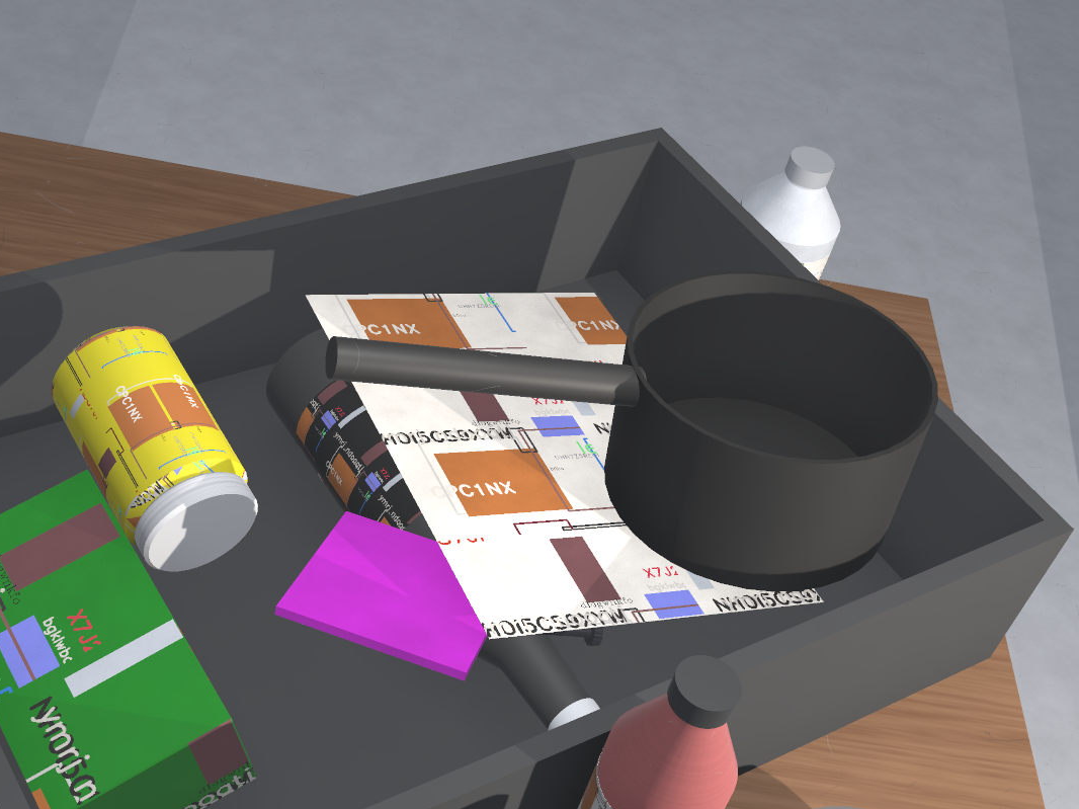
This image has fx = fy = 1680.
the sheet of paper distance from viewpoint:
0.96 m
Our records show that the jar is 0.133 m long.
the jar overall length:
0.133 m
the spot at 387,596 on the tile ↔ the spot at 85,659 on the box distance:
0.154 m
